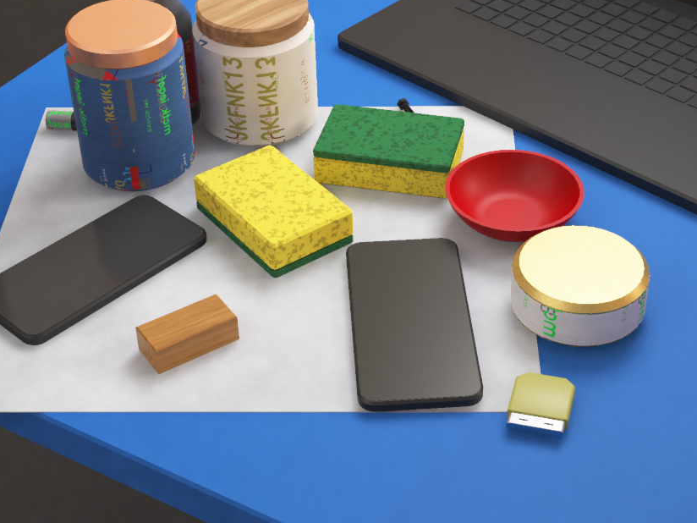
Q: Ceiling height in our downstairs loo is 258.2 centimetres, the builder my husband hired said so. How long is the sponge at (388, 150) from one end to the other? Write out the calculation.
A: Depth ≈ 99.2 cm
Edge pixels: (317, 141), (460, 159)
Size in pixels = sqrt((460 - 317)^2 + (159 - 141)^2) = 144 px
Focal length ≈ 1410 px
Actual size = depth * size in pixels / focal length = 99.2 * 144 / 1410 = 10.1 cm
